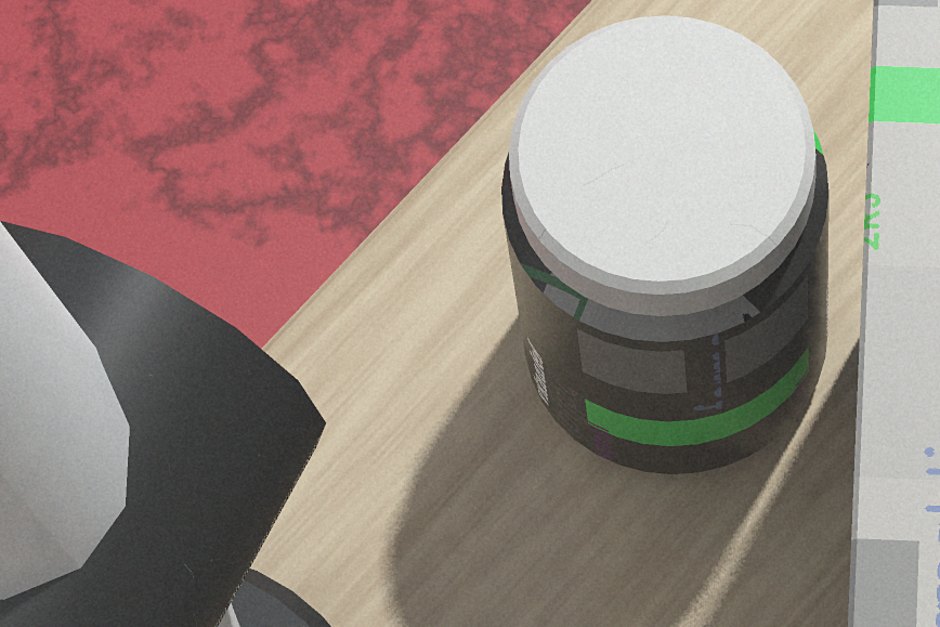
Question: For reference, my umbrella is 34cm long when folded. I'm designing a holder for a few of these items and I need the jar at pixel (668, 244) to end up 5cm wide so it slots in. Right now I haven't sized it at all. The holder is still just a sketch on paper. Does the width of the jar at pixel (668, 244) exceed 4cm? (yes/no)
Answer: yes

